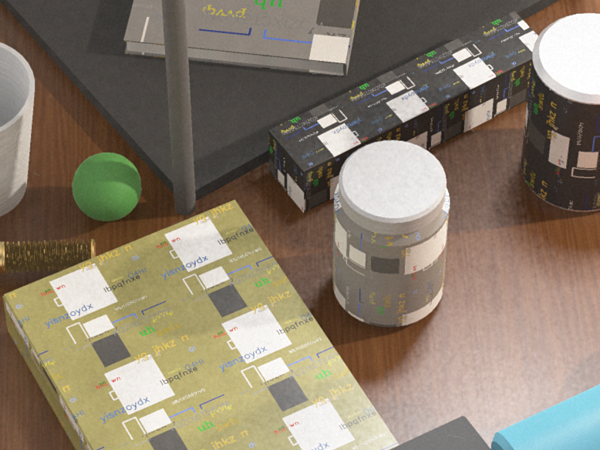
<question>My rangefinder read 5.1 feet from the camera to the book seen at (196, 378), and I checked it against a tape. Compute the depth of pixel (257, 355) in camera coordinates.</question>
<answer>5.1 feet.</answer>
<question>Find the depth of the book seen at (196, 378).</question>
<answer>5.1 feet.</answer>
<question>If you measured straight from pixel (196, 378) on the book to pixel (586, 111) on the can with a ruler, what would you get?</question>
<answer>1 foot.</answer>
